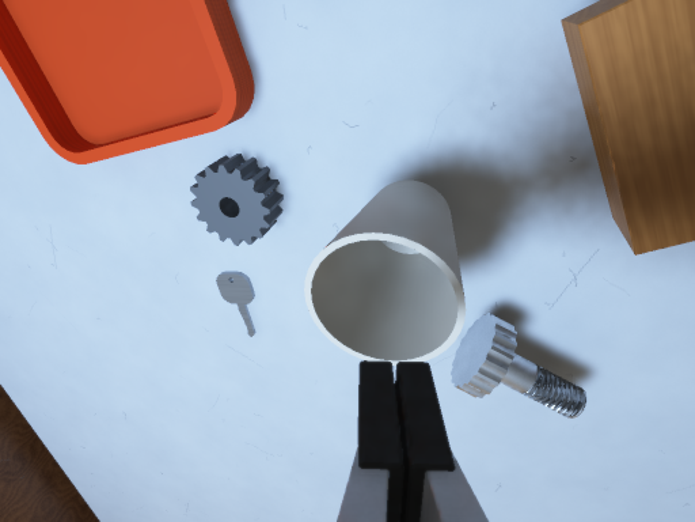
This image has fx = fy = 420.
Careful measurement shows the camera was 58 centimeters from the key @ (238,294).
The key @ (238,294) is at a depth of 58 centimeters.
